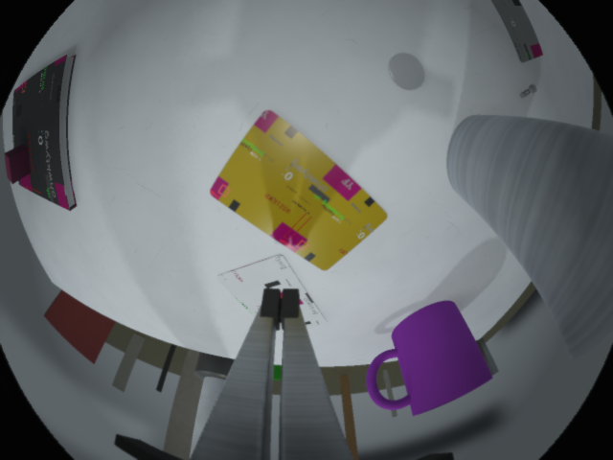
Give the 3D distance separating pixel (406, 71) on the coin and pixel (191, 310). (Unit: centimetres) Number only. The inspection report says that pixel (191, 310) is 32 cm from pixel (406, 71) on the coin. 32
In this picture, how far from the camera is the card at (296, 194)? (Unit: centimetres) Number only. 13.9
